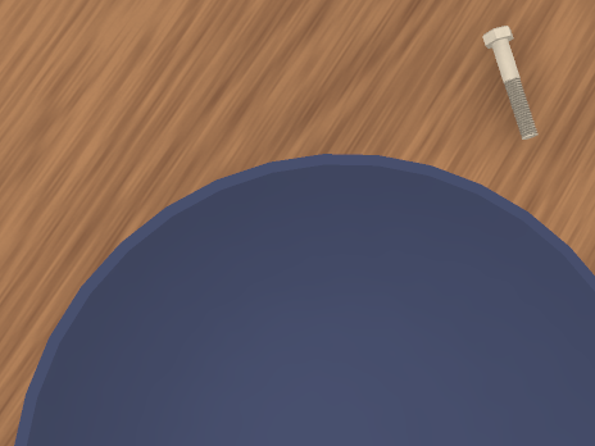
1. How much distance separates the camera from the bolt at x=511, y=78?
11.1 in
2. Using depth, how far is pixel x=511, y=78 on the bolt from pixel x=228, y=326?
5.1 in
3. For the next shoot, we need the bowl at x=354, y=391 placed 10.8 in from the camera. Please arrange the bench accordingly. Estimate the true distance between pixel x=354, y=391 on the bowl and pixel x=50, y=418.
3.9 in
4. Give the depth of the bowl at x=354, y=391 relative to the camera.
10.3 in
